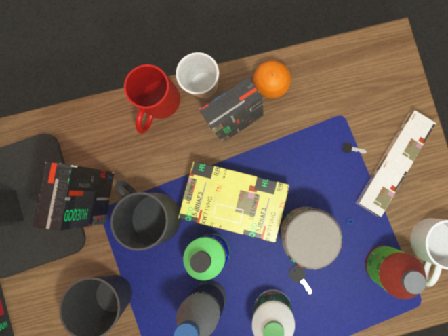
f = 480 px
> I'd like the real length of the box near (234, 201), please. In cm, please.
about 16.2 centimetres
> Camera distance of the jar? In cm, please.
about 69.1 centimetres
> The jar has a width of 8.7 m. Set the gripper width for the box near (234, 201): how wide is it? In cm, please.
about 9.4 centimetres
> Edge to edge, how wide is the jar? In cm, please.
Roughly 8.7 centimetres. The 8.7 m figure must have the wrong number or unit.
